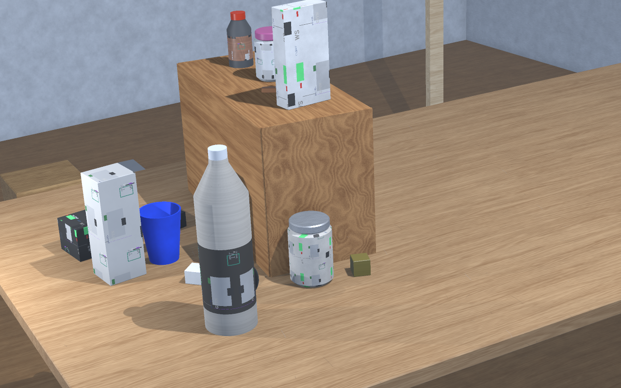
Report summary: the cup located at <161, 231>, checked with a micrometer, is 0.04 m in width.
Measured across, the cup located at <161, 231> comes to 0.04 m.
